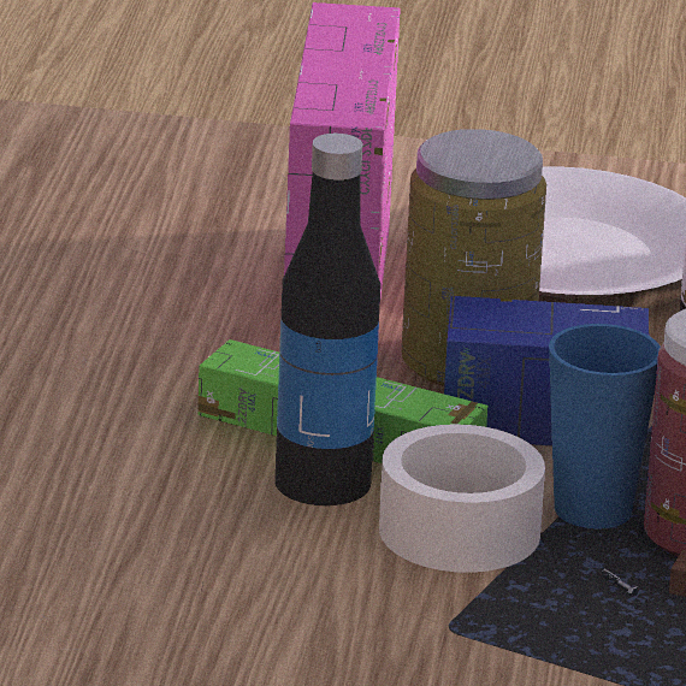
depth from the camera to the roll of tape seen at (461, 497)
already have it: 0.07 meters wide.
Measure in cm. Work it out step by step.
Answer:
True size ≈ 7.0 cm, as given
Edges: (380, 494), (541, 502)
Size in the image = √((541 − 380)² + (502 − 494)²) = 161 px
Focal length ≈ 4120 px
Distance = focal length × true size ÷ size in the image = 4120 × 7.0 ÷ 161 = 179.1 cm
